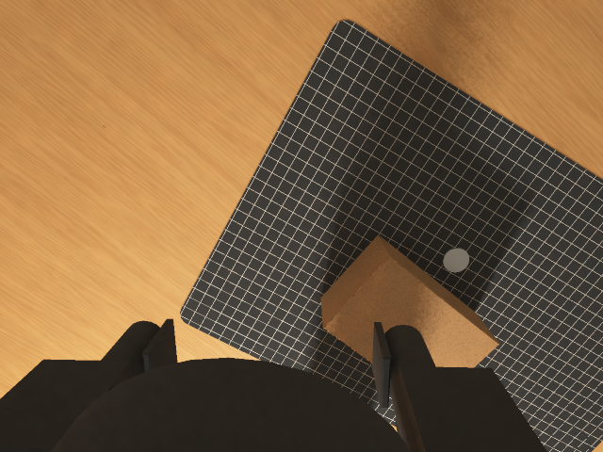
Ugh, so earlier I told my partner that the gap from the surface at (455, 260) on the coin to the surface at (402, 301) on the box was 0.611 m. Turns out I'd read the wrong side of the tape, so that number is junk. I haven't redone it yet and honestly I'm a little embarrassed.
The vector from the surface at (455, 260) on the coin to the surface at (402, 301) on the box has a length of 0.07 m.
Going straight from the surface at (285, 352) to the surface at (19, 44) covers 0.307 m.
